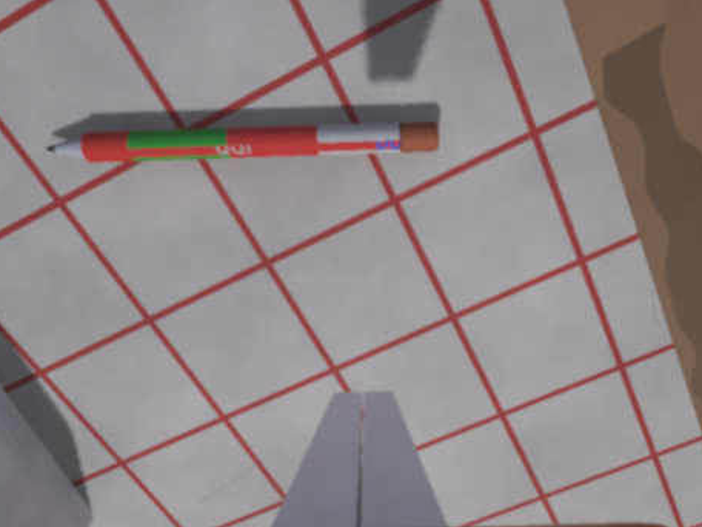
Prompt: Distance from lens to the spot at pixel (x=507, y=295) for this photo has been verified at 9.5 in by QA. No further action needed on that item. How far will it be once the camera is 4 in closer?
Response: 5.5 in

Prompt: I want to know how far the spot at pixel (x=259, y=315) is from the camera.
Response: 9.8 in

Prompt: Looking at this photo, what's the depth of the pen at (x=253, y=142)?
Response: 8.1 in

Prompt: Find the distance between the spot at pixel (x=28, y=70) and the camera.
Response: 8.2 in

